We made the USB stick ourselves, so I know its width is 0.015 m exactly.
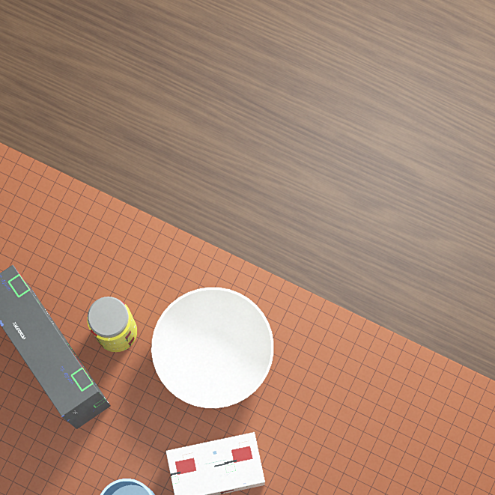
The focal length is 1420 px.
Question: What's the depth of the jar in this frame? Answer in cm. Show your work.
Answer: Actual size ≈ 5.8 cm
Edges: (93, 333), (131, 314)
Size in the image = √((131 − 93)² + (333 − 314)²) = 42 px
Depth = focal length × actual size / size in the image = 1420 × 5.8 / 42 = 196.1 cm
